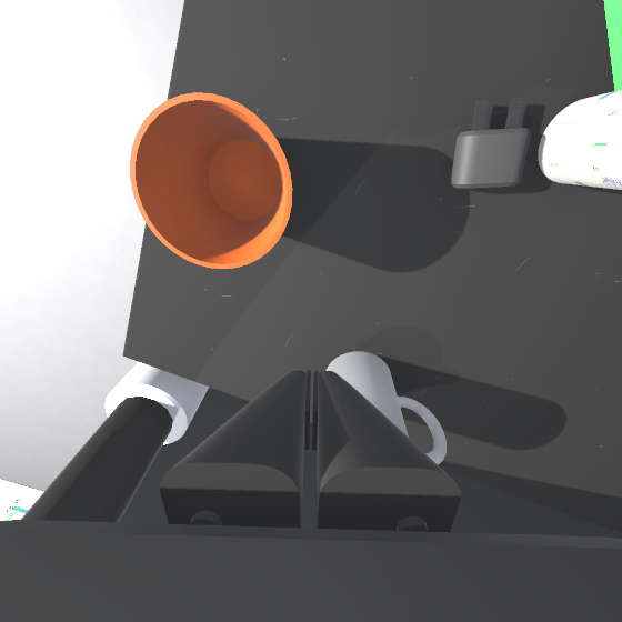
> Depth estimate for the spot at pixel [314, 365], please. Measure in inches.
12.5 inches
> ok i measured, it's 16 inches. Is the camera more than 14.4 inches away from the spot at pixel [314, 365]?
yes
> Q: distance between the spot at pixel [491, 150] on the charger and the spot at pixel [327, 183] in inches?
5.7 inches
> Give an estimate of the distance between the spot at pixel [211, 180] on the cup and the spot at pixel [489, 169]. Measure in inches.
10.1 inches
